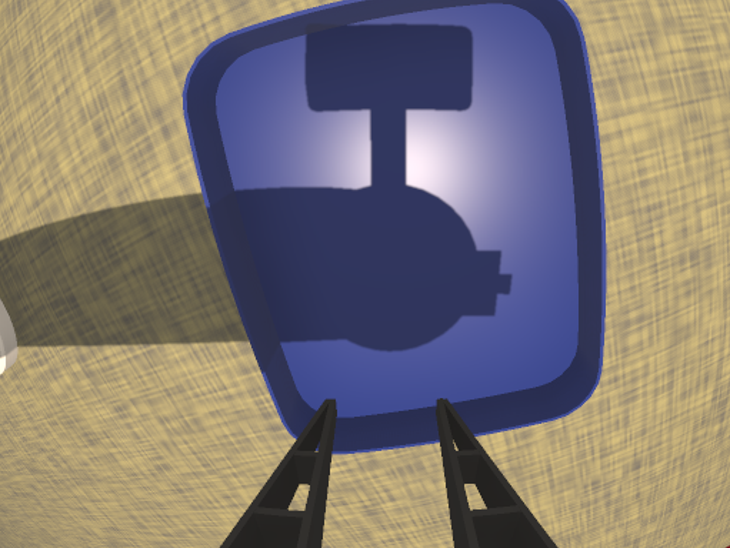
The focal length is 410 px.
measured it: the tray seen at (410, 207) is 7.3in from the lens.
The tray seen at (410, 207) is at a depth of 7.3in.
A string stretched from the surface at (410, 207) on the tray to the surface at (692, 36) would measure 7.3in.
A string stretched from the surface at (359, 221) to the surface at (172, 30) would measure 5.5in.
